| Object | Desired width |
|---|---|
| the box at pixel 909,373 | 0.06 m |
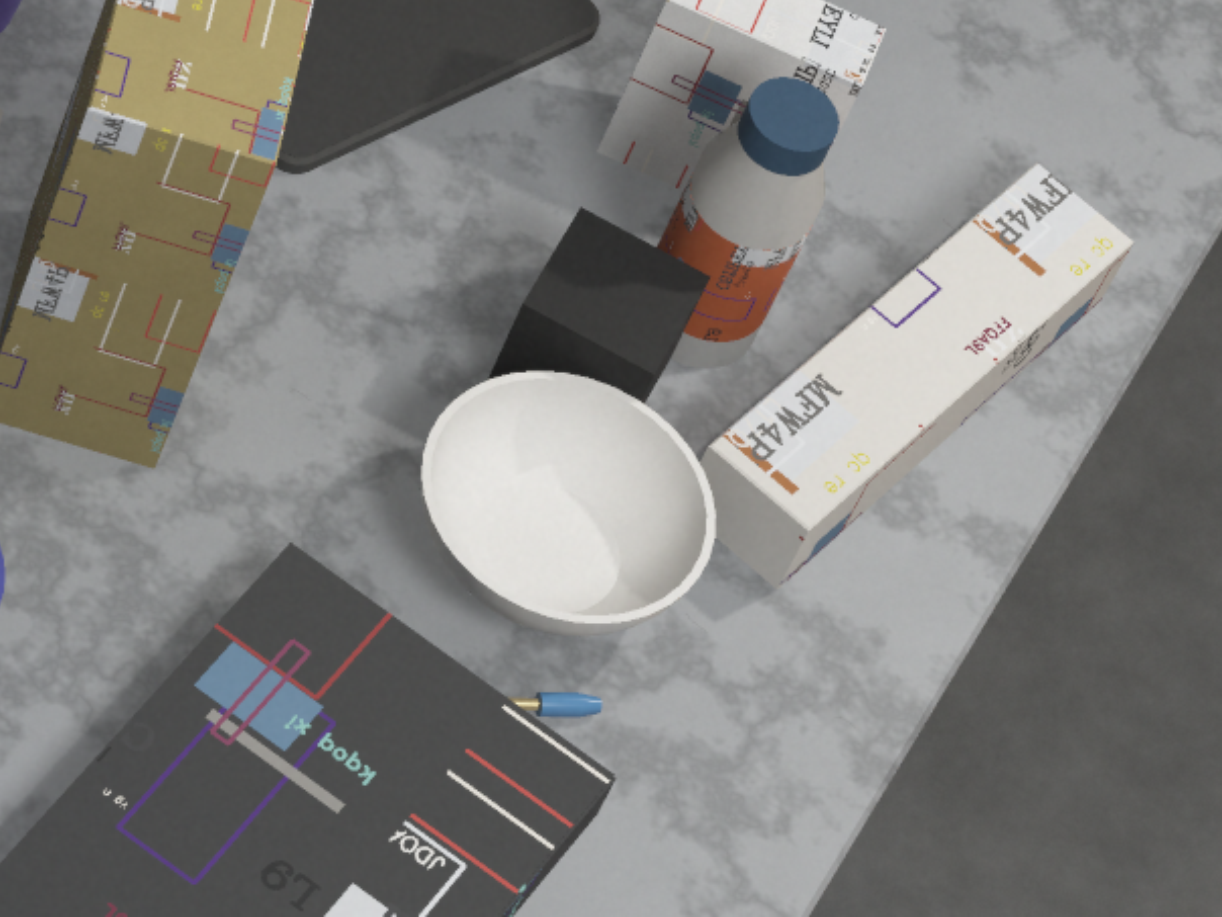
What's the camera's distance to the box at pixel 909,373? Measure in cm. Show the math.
Actual span ≈ 4.8 cm
Endpoints: (859, 316), (957, 427)
Span in pixels = √((957 − 859)² + (427 − 316)²) = 148 px
Focal length ≈ 6650 px
Depth = focal length × actual span ÷ span in pixels = 6650 × 4.8 ÷ 148 = 215.7 cm
